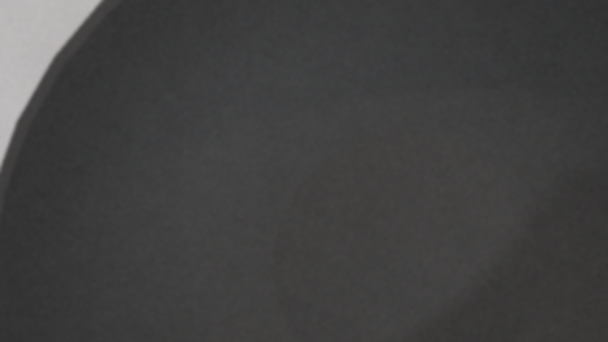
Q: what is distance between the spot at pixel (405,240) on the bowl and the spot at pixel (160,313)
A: Approx. 2.8 inches
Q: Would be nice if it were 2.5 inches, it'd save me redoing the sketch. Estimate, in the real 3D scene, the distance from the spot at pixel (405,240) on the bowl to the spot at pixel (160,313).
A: Approx. 2.8 inches
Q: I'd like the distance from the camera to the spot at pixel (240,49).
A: Approx. 9.1 inches
